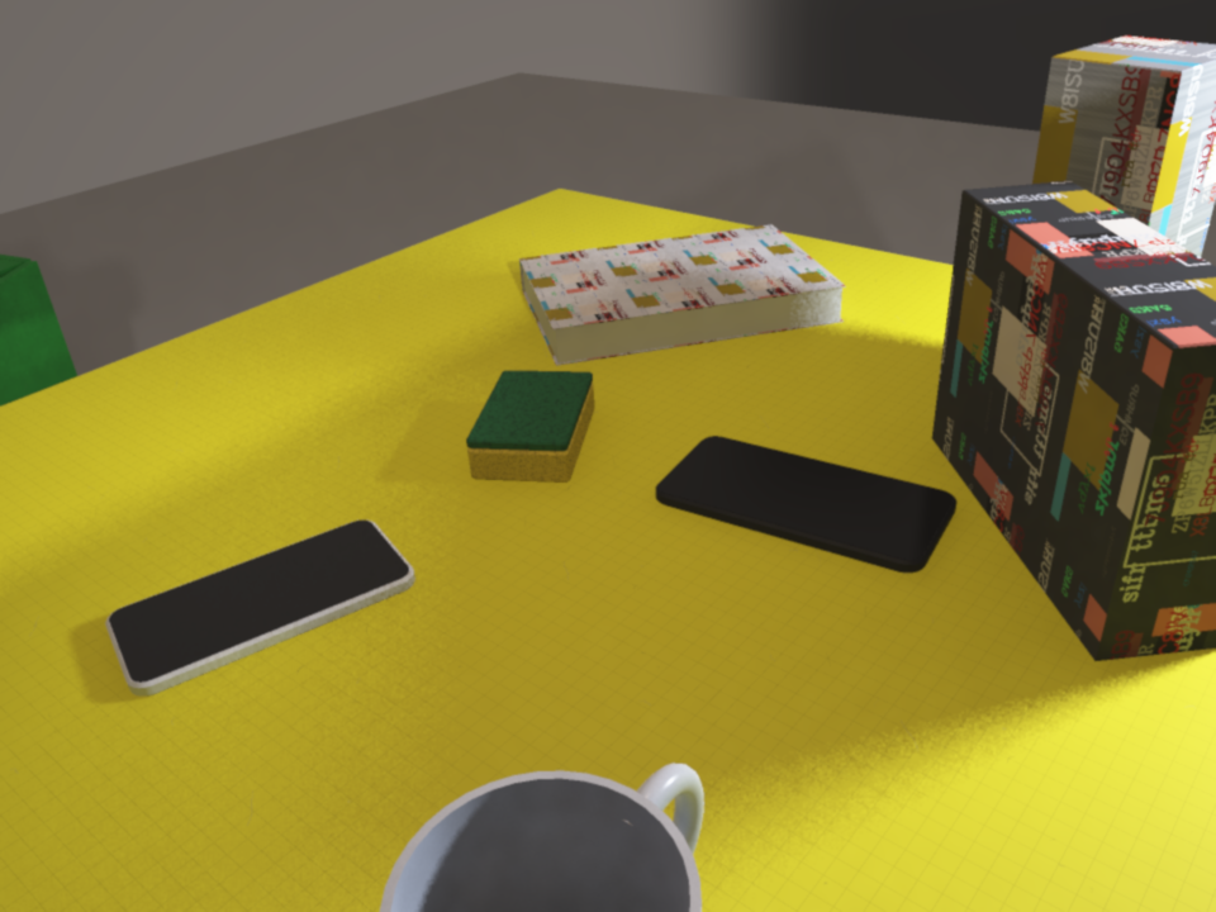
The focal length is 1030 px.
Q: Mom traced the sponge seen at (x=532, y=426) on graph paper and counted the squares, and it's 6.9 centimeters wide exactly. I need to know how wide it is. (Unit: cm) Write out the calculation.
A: Actual span = 6.9 cm (from the question)
So the width is 6.9 cm.
